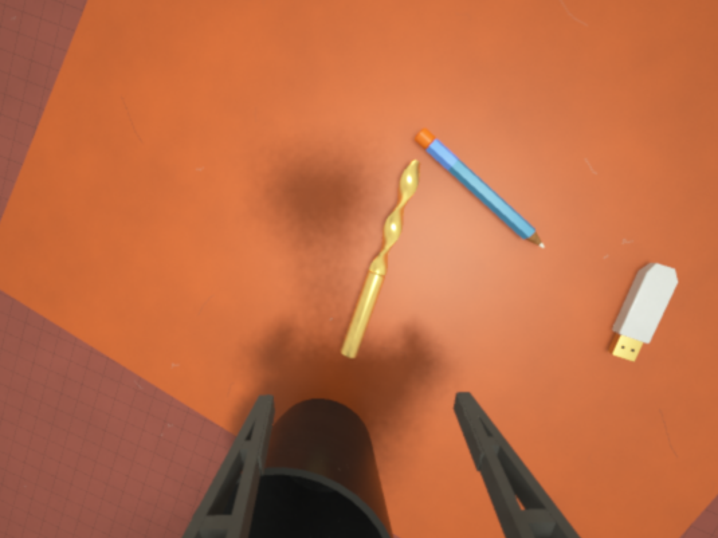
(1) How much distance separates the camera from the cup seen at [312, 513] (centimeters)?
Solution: 21 cm
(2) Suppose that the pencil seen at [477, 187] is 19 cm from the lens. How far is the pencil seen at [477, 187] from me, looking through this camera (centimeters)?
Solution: 19 cm
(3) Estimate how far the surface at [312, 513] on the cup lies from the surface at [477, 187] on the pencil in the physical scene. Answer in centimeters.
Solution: 21.1 cm
